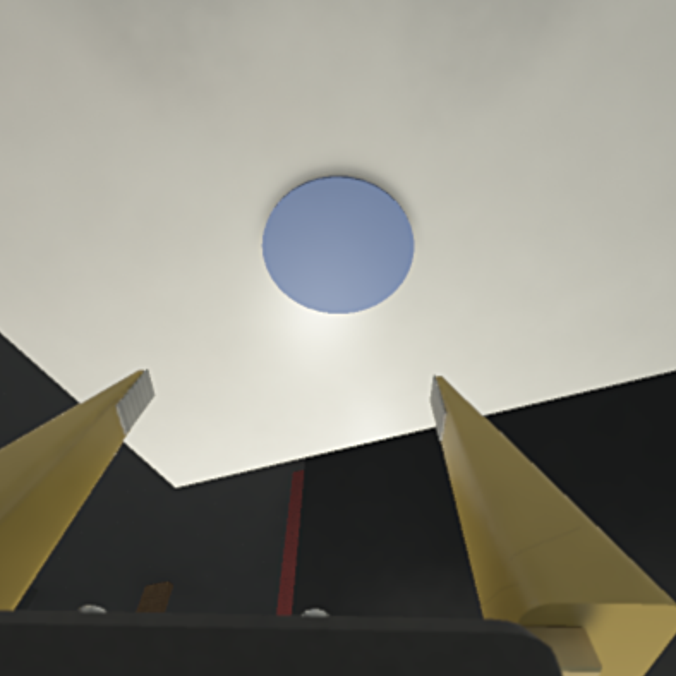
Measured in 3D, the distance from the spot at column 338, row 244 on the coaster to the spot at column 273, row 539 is 201.9 cm.
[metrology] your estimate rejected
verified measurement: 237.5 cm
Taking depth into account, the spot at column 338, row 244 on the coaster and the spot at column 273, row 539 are 237.5 cm apart.
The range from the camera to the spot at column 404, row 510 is 73.2 cm.
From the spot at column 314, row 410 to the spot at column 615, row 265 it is 29.3 cm.
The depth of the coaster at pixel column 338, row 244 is 25.3 cm.
